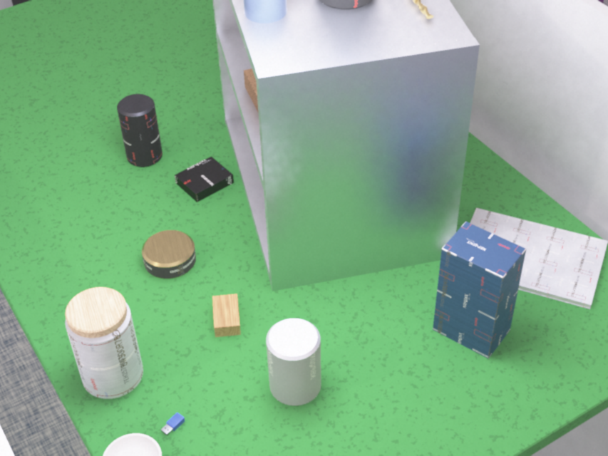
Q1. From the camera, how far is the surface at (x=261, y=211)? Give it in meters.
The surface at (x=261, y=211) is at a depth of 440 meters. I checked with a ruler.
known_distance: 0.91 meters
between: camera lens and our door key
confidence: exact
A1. I think there's been a mix-up: it looks like 1.6 meters, not 440 meters.

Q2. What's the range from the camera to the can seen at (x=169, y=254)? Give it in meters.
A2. ~1.5 meters

